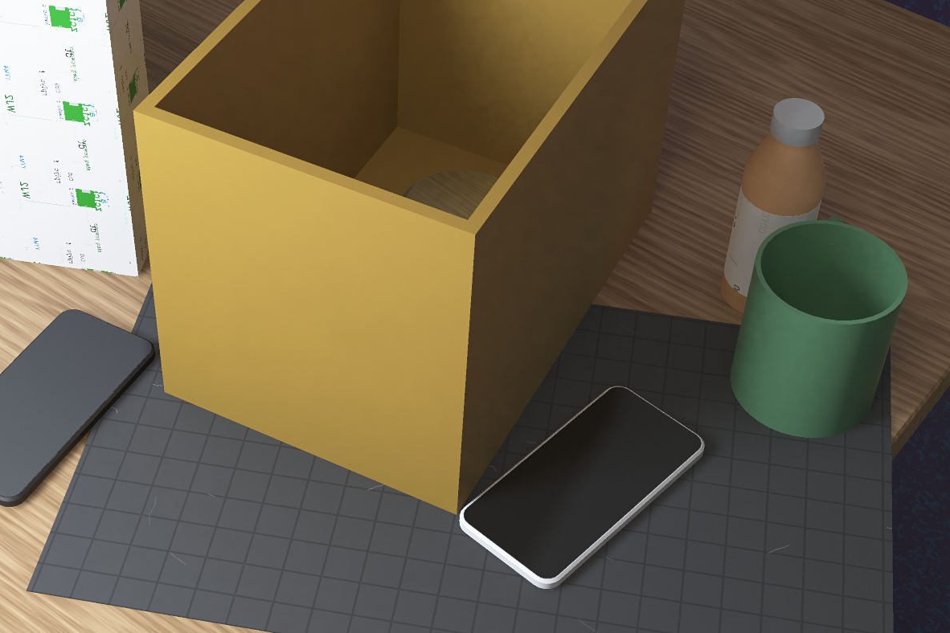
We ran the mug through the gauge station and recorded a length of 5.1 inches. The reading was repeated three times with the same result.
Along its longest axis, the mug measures 5.1 inches.
